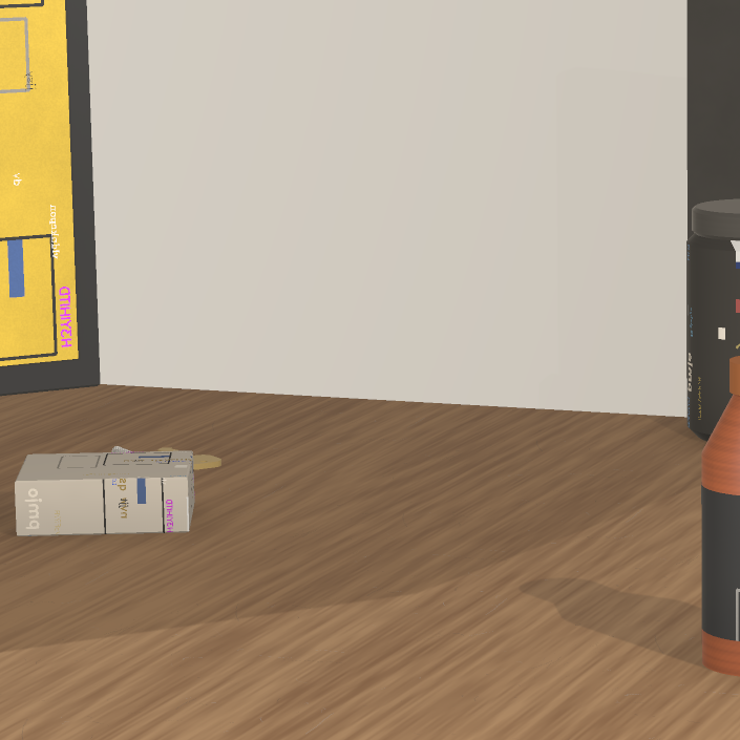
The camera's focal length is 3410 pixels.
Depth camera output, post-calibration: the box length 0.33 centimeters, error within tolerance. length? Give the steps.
0.33 centimeters can't be right, so I'll go by the picture.
Distance from the camera ≈ 167.4 cm
Endpoints: (15, 495), (193, 491)
Size in pixels = √((193 − 15)² + (495 − 491)²) = 178 px
True size = distance from the camera × size in pixels / focal length = 167.4 × 178 / 3410 = 8.7 cm
